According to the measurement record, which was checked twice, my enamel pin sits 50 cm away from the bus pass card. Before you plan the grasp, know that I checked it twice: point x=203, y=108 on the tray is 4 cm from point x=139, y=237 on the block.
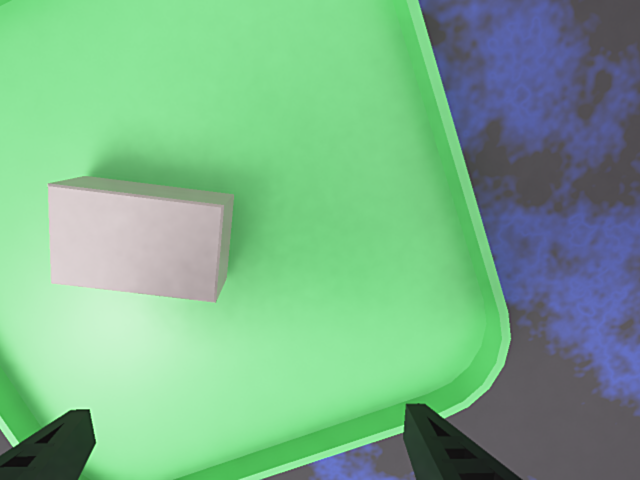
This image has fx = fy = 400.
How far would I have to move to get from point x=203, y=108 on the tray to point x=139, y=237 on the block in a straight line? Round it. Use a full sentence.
The Euclidean distance from point x=203, y=108 on the tray to point x=139, y=237 on the block measures 4 cm.

